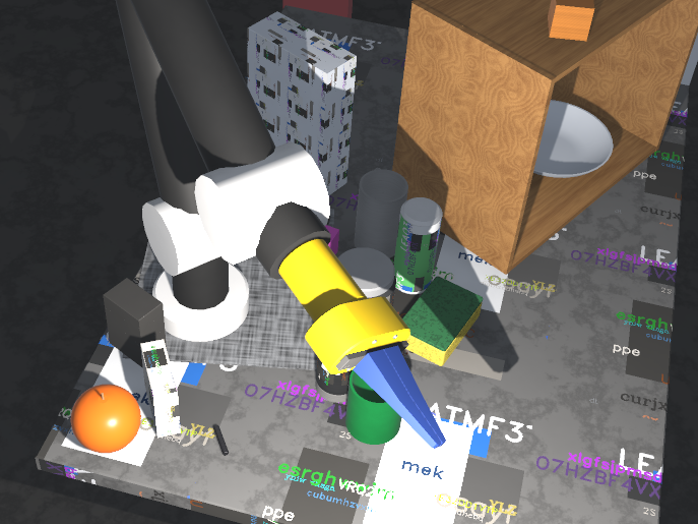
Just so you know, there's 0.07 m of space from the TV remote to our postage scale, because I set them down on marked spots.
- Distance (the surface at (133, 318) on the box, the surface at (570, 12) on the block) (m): 0.63
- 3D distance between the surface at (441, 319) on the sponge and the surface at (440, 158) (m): 0.23
